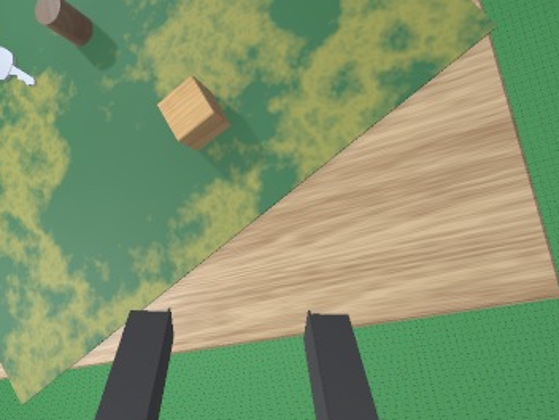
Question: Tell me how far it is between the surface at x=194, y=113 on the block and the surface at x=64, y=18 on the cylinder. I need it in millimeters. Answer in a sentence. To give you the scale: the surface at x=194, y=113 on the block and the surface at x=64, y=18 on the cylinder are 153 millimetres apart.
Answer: The direct distance between the surface at x=194, y=113 on the block and the surface at x=64, y=18 on the cylinder works out to 153 millimetres.

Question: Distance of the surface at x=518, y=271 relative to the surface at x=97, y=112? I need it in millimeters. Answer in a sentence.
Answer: The 3D distance between the surface at x=97, y=112 and the surface at x=518, y=271 comes to 346 millimetres.

